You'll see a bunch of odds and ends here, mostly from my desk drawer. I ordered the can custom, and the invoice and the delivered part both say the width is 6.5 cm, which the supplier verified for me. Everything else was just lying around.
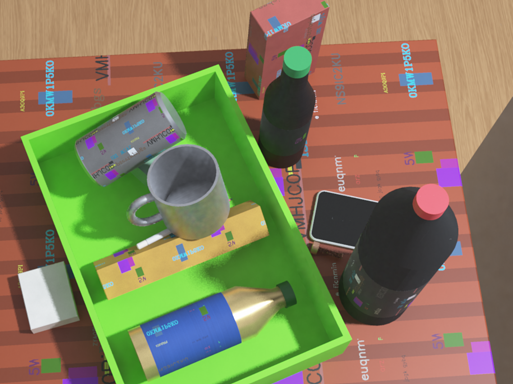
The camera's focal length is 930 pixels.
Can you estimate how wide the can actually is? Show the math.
Real size = 6.5 cm (from the question)
No estimate is needed, so the answer is 6.5 cm.
